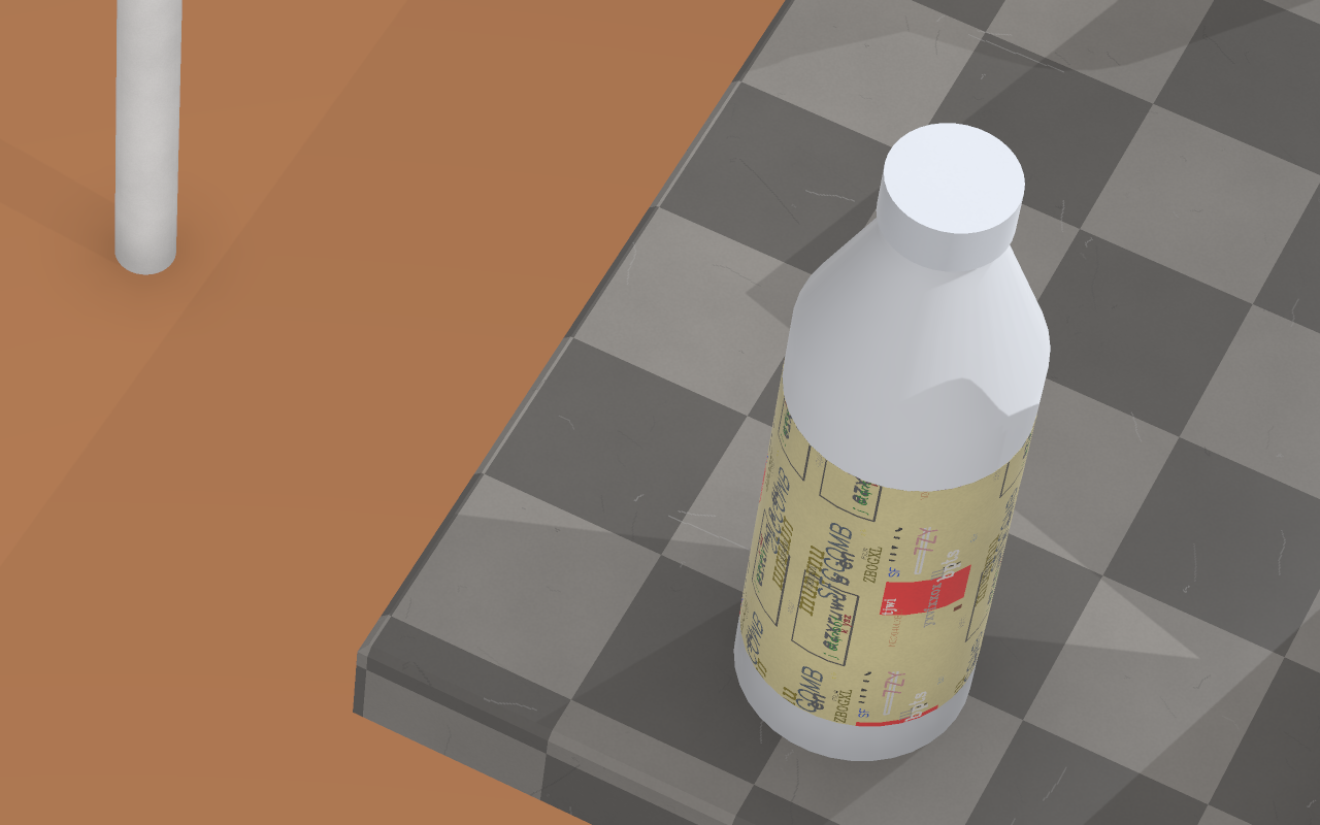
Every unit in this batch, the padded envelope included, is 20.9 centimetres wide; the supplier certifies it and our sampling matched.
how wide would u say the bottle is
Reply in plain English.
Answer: Around 5.6 centimetres across.
